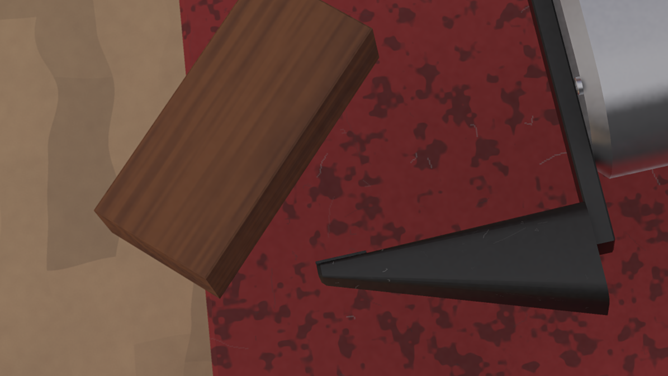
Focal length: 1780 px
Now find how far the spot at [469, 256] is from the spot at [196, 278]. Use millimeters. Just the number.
78

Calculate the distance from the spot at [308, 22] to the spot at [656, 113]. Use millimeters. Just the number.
103

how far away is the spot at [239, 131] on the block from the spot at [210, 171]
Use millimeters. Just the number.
14

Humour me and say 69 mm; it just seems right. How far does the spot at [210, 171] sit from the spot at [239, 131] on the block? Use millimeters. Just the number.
14

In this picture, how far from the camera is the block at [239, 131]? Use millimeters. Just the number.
507

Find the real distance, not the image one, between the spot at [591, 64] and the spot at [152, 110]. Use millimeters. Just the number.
885

